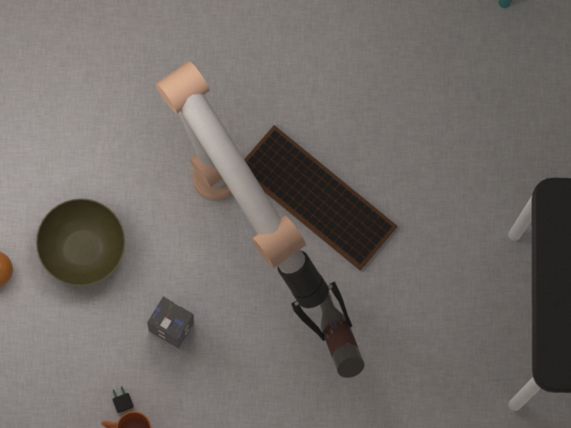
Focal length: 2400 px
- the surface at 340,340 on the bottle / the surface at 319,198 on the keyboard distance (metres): 0.4
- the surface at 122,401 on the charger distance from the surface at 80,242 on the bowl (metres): 0.4
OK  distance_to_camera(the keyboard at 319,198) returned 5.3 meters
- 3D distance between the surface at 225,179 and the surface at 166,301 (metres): 0.4
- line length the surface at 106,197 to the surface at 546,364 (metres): 1.1
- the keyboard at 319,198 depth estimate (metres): 5.3
